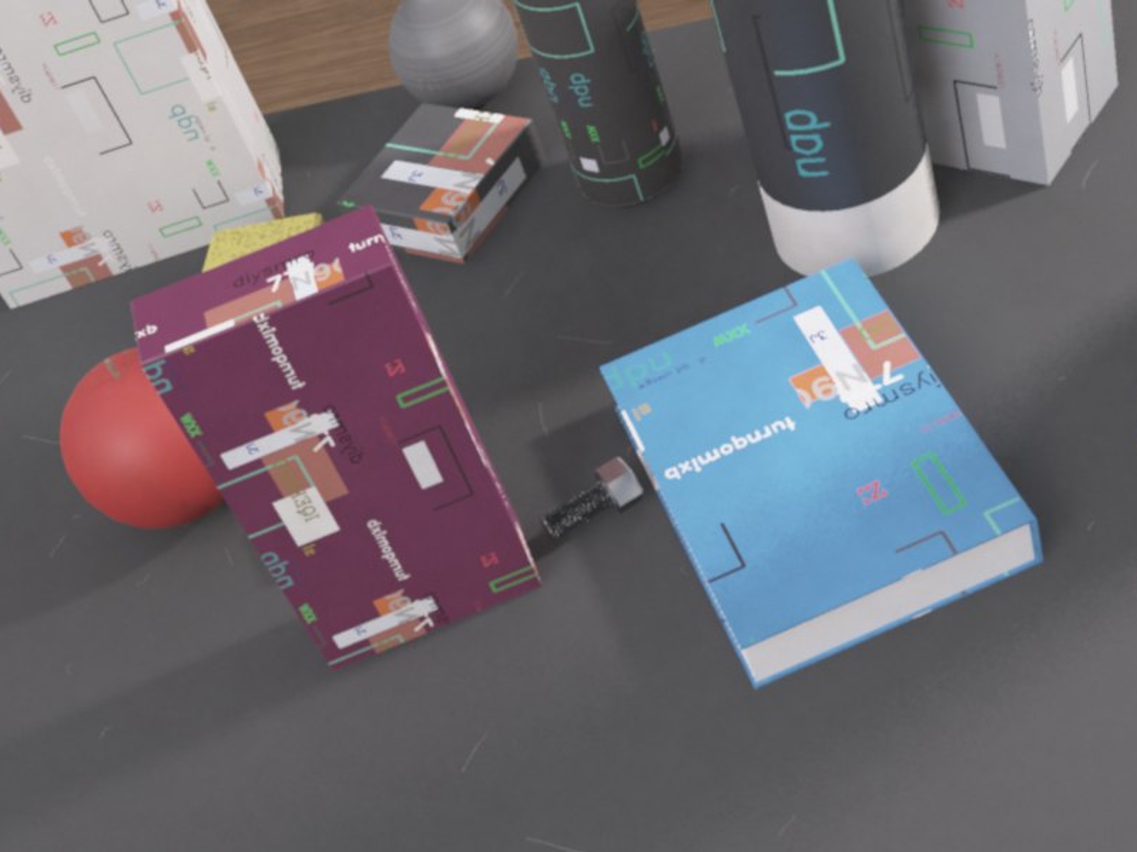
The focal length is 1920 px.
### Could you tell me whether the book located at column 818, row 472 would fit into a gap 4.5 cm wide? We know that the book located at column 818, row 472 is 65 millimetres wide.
No.

